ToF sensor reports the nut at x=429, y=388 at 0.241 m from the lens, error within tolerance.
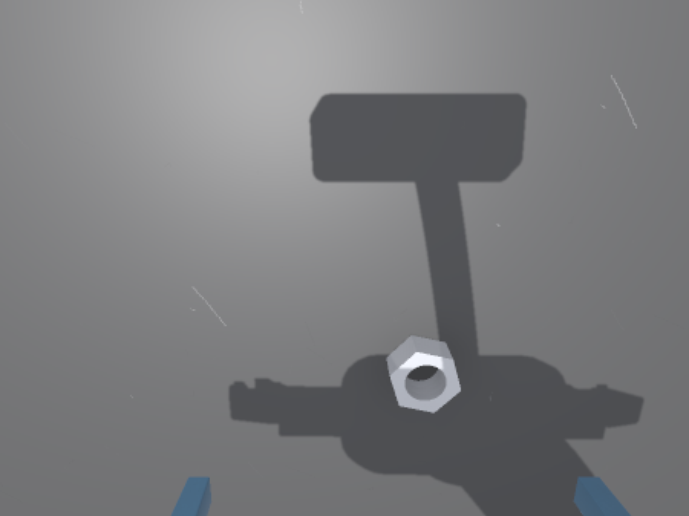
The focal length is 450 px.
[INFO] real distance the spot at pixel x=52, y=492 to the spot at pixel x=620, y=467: 0.344 m.
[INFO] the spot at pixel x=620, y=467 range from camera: 0.27 m.
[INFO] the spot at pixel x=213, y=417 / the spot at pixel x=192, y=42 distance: 0.197 m.
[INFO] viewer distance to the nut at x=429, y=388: 0.241 m.
